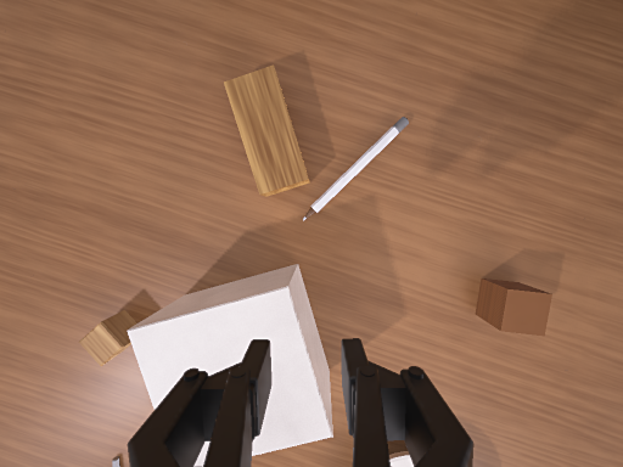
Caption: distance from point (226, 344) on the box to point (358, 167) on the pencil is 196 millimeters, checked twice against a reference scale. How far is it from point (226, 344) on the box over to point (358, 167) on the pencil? 196 millimeters
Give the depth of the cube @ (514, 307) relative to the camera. The depth is 234 millimeters.
